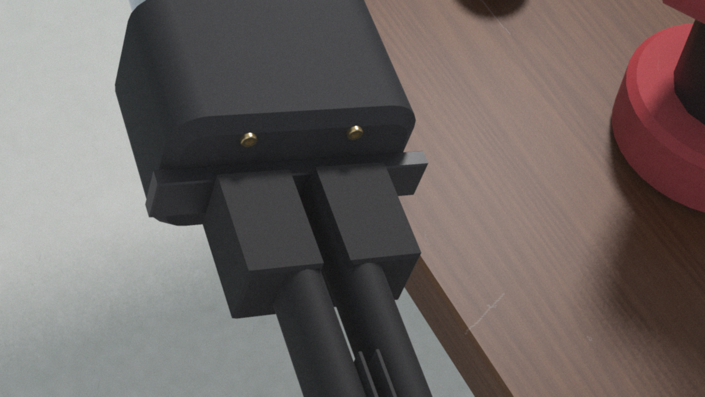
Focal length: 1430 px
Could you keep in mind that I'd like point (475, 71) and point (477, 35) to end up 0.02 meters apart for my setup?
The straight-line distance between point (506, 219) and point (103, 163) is 1.275 meters.
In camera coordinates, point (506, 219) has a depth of 0.664 meters.
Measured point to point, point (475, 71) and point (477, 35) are 0.027 meters apart.
